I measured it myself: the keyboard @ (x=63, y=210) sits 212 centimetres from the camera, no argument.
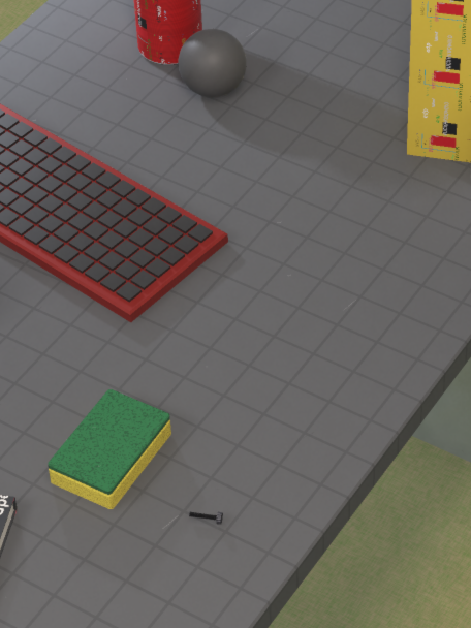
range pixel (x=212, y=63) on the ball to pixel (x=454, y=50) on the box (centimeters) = 29
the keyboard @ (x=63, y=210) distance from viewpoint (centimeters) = 212
